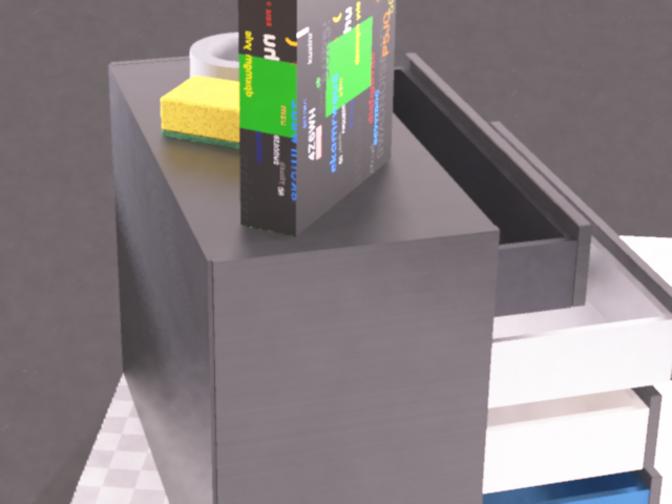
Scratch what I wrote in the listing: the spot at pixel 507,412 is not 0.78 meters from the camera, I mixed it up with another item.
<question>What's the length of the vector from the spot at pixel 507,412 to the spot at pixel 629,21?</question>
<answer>3.87 meters.</answer>
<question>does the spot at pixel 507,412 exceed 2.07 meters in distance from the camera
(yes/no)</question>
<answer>No.</answer>
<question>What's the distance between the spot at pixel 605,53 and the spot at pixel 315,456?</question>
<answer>3.79 meters.</answer>
